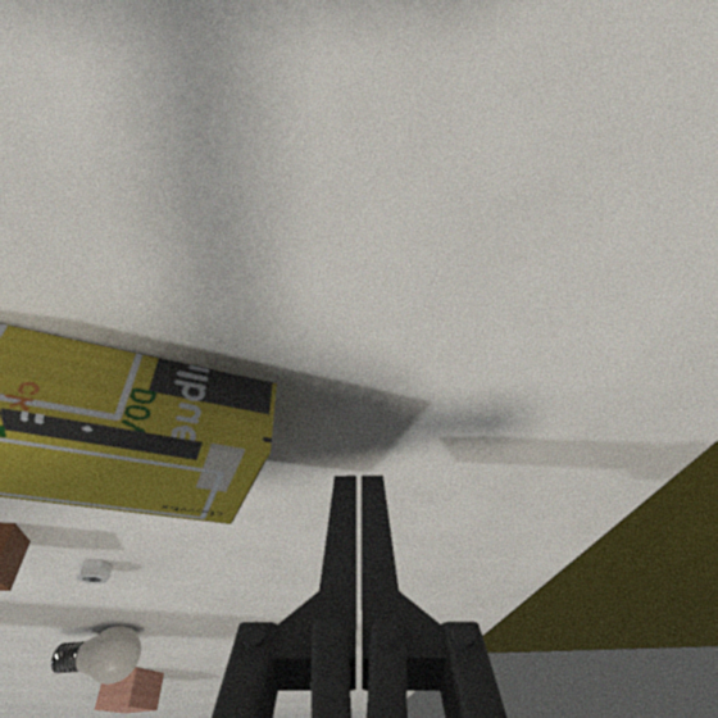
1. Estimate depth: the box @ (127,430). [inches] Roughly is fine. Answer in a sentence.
The box @ (127,430) has a depth from the camera of 4 inches.
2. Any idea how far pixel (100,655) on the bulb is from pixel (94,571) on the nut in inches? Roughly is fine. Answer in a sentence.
From pixel (100,655) on the bulb to pixel (94,571) on the nut it is 4 inches.
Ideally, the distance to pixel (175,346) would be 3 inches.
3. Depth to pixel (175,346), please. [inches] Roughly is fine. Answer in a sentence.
Seen from the camera, pixel (175,346) lies at a depth of 5 inches.
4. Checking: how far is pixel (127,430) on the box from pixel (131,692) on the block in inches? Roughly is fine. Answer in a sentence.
The Euclidean distance from pixel (127,430) on the box to pixel (131,692) on the block measures 17 inches.
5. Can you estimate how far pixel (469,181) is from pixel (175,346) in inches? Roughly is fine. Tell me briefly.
As the crow flies, pixel (175,346) to pixel (469,181) is 3 inches.
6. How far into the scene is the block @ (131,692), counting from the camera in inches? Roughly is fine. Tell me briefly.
The block @ (131,692) is at a depth of 16 inches.
